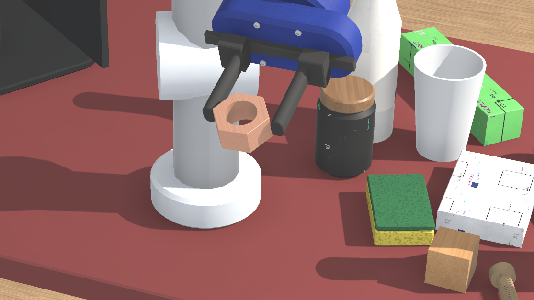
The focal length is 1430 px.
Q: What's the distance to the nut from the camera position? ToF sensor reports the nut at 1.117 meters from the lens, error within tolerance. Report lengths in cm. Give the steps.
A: Distance from the camera = 111.7 cm (from the question)
No estimate is needed, so the answer is 111.7 cm.
